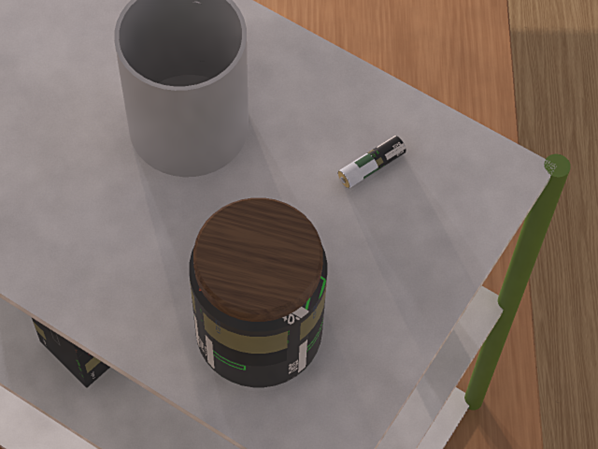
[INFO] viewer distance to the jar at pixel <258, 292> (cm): 85.4
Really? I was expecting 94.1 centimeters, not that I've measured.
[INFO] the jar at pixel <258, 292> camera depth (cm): 85.4
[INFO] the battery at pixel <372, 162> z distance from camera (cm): 101.6
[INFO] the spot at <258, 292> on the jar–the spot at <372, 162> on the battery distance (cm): 19.7
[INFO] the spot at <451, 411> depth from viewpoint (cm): 144.1
